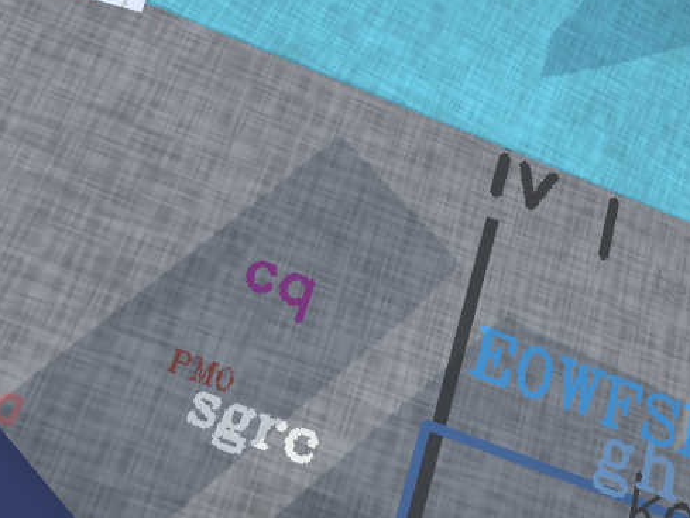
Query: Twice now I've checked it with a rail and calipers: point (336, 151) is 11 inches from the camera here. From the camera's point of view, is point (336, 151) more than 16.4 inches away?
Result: no
